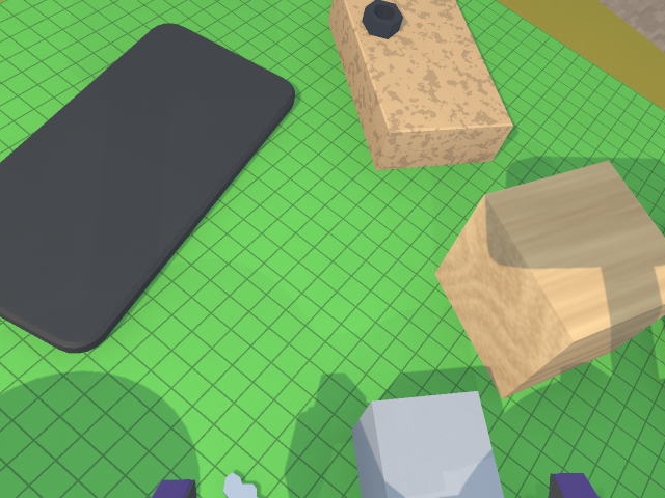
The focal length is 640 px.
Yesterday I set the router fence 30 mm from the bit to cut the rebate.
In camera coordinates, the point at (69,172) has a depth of 258 mm.
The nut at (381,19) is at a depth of 294 mm.
